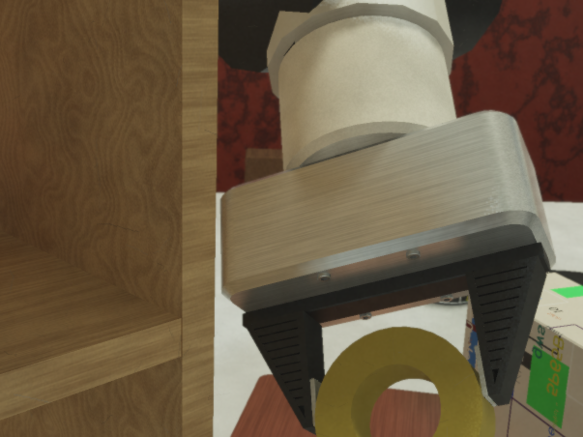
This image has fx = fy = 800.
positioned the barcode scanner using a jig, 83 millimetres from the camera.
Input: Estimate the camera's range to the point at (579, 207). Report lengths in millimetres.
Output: 1215 millimetres.
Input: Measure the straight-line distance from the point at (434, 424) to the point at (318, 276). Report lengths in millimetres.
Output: 321 millimetres.
